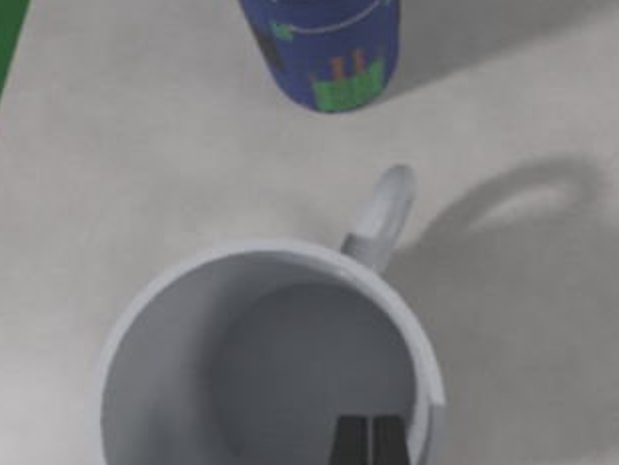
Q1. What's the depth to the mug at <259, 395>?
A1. Approximately 261 mm.

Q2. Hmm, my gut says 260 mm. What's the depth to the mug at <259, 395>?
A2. The depth is 261 mm.

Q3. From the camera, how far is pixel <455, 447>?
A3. The camera is 253 mm from pixel <455, 447>.

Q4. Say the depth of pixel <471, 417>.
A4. 254 mm.

